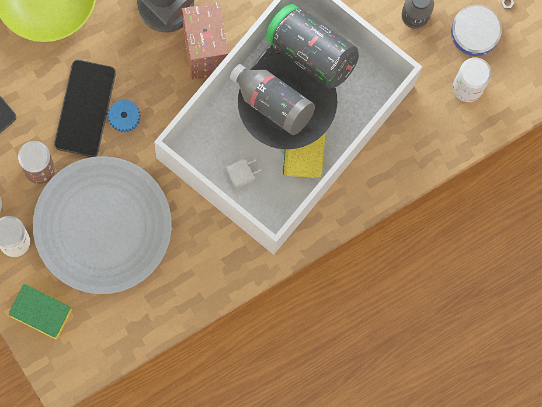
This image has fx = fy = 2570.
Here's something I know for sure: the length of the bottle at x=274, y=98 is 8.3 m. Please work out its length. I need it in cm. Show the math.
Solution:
8.3 m can't be right, so I'll go by the picture.
Depth ~ 428.2 cm
Opposite edges: (233, 69), (307, 122)
Apparent size = sqrt((307 - 233)**2 + (122 - 69)**2) = 91 px
True size = depth * apparent size / focal length = 428.2 * 91 / 2570 = 15.2 cm
